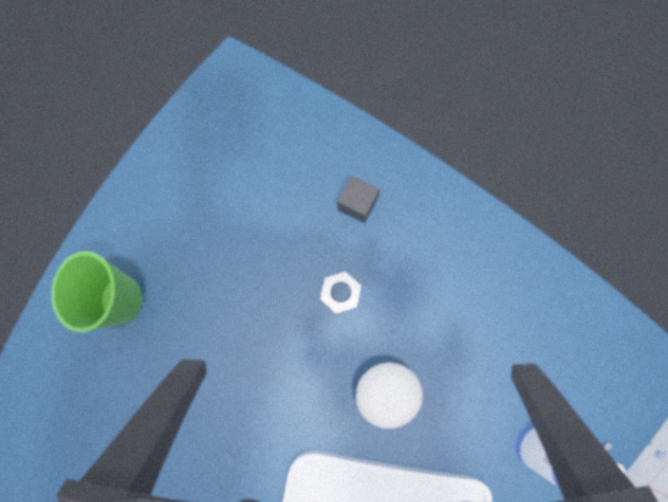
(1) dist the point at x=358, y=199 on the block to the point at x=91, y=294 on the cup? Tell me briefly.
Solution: Looks like 0.28 m.
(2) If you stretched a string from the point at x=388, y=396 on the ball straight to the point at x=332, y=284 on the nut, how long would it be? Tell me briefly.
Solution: Around 0.114 m.
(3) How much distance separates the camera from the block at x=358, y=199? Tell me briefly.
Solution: Roughly 0.404 m from the viewpoint.
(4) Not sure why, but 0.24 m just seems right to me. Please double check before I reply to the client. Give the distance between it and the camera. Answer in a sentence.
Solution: It's roughly 0.404 m from the lens.
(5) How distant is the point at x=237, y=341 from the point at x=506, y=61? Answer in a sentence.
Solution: They're about 1.223 m apart.
